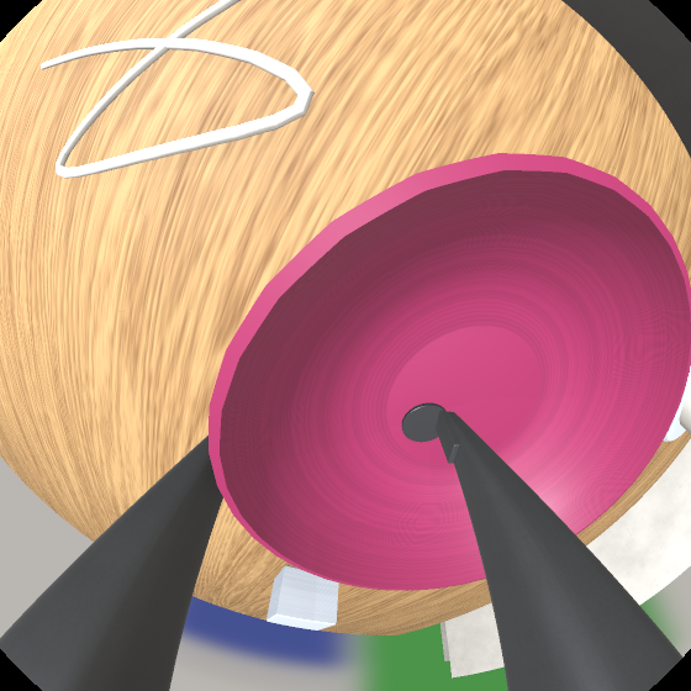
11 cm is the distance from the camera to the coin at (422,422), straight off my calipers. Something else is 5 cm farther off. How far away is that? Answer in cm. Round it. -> 16 cm
